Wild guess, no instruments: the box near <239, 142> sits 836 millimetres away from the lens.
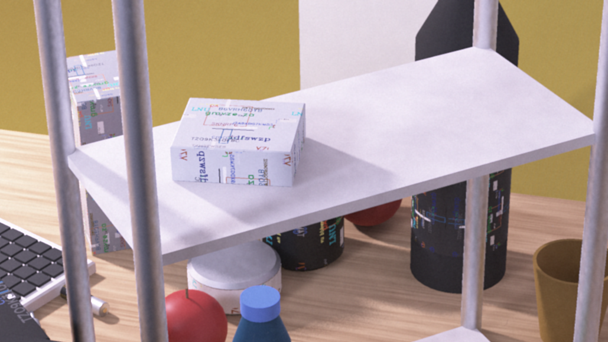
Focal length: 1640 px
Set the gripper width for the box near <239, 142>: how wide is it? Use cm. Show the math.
Distance from the camera: about 112.7 cm
Endpoints: (173, 138), (303, 145)
Size in the image = sqrt((303 - 173)^2 + (145 - 138)^2) = 130 px
Physical size = distance from the camera * size in the image / focal length = 112.7 * 130 / 1640 = 8.9 cm
